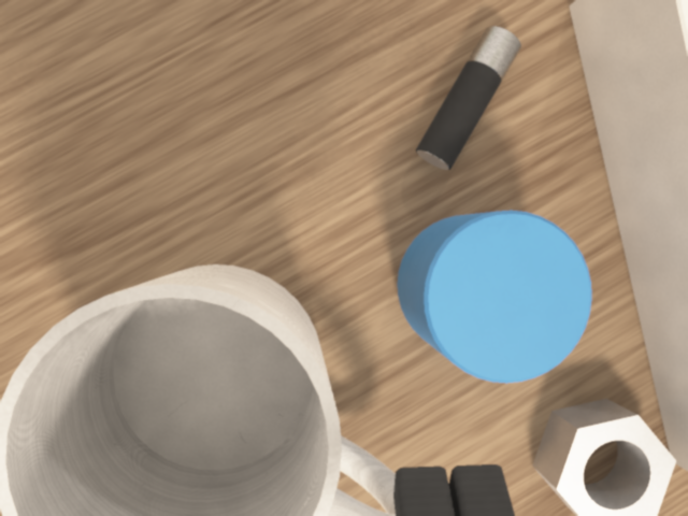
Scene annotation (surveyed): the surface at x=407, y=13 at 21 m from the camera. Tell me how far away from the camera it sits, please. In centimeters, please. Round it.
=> That 21 m doesn't fit this picture. I'd estimate 21 cm.
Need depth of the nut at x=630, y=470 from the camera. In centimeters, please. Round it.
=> The camera is 21 cm from the nut at x=630, y=470.
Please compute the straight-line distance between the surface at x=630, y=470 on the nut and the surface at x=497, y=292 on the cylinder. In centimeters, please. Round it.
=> Approximately 10 cm.
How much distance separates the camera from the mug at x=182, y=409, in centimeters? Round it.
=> Around 20 cm.
